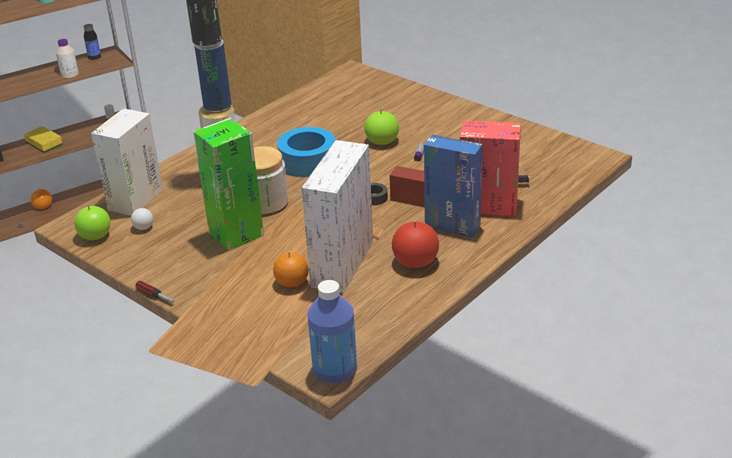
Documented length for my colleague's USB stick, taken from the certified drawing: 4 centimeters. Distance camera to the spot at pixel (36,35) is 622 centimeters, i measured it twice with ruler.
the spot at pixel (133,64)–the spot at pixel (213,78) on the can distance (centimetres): 202
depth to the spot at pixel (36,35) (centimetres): 622
